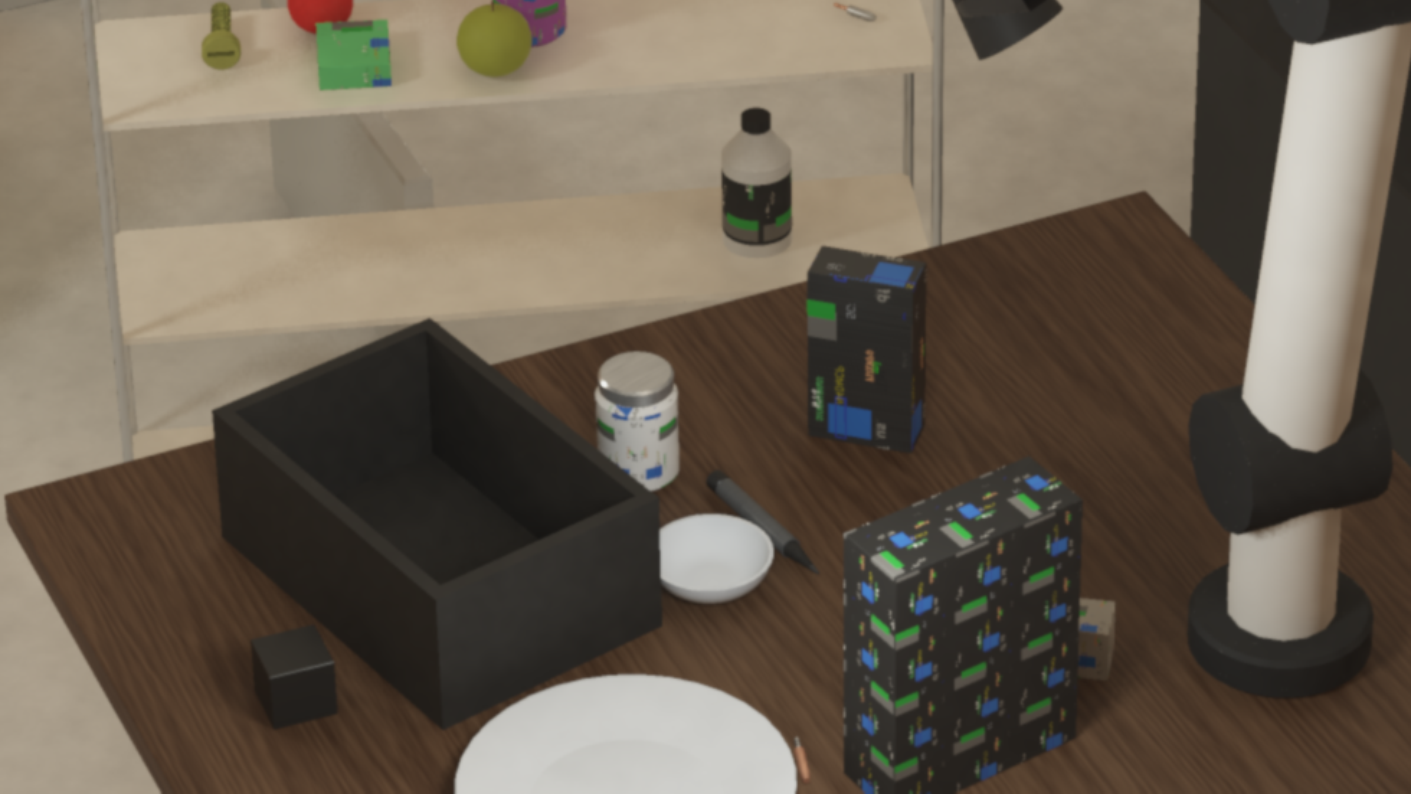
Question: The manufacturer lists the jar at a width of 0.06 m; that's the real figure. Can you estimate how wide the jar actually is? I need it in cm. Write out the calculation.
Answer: Physical span = 6.0 cm (given)
There's nothing to calculate: the width is 6.0 cm.
